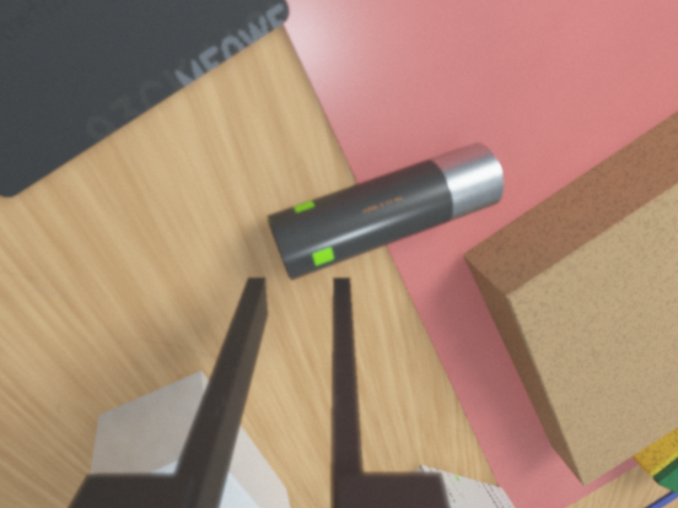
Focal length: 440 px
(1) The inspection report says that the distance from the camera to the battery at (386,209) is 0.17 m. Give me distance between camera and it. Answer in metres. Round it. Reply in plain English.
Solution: The answer is 0.17 m.
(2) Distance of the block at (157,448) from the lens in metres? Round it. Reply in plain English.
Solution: The depth is 0.19 m.
